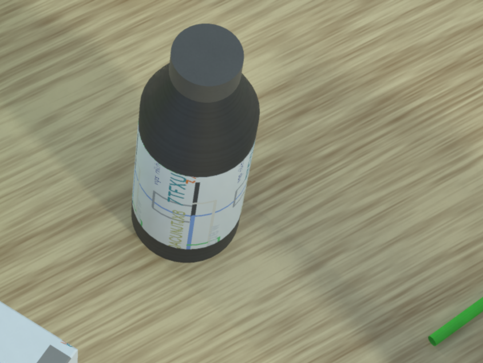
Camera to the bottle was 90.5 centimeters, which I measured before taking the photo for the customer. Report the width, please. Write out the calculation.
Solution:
Depth = 90.5 cm (given)
Endpoints: (137, 135), (253, 150)
Size in the image = sqrt((253 - 137)**2 + (150 - 135)**2) = 117 px
Focal length ~ 1830 px
Real size = depth * size in the image / focal length = 90.5 * 117 / 1830 = 5.8 cm
